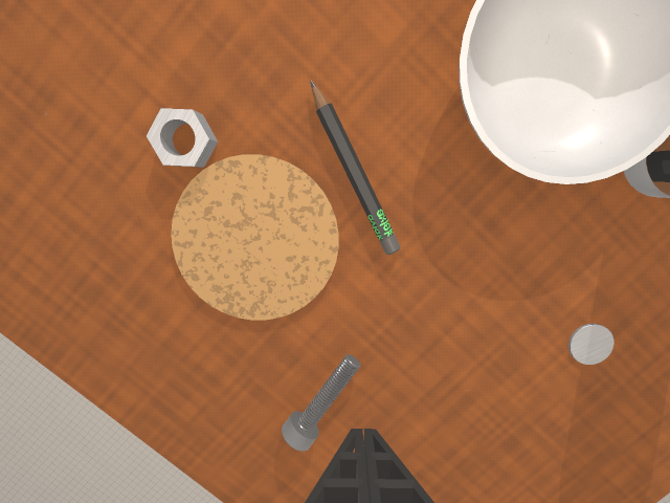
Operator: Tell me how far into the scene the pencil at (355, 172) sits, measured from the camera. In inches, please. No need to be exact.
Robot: Around 7 in.
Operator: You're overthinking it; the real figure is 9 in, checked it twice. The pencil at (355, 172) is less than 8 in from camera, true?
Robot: No.
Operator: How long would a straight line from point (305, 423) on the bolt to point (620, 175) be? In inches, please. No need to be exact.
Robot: Around 10 in.
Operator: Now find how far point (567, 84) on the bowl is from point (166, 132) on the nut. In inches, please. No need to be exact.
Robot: Around 10 in.
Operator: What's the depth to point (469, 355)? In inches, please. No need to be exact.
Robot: Around 10 in.
